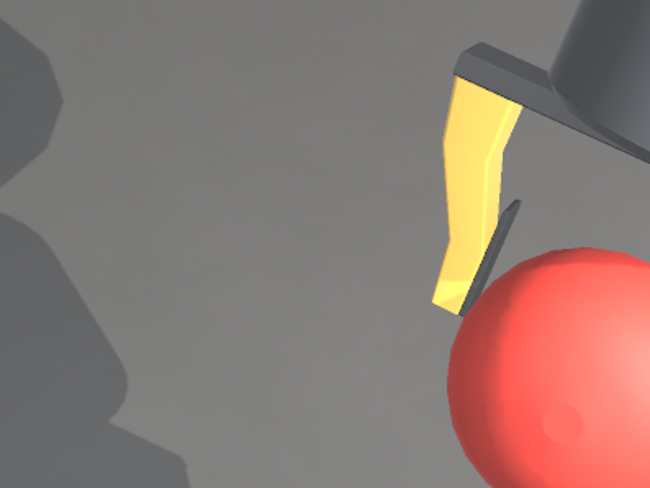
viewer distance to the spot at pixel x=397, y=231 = 71 centimeters
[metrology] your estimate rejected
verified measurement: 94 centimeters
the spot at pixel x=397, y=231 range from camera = 94 centimeters
